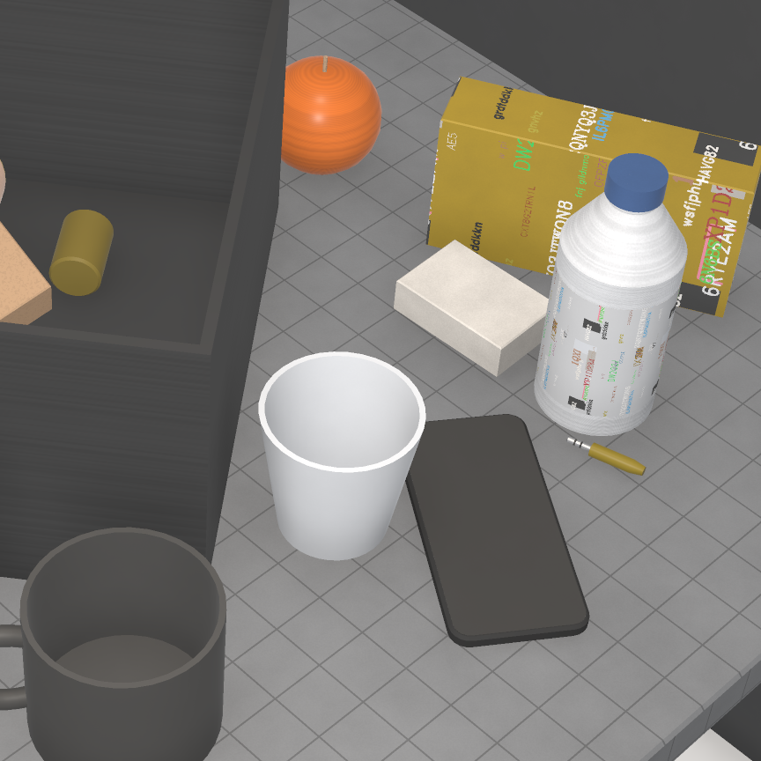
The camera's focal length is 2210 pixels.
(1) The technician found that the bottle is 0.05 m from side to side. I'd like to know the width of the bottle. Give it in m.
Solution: 0.05 m
